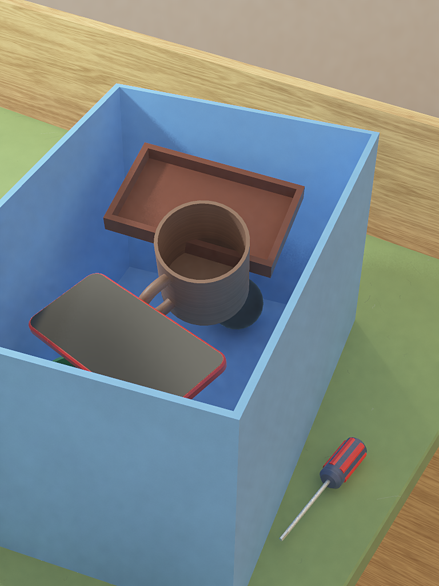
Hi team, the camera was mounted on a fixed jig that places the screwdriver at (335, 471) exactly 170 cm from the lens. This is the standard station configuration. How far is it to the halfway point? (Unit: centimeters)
85

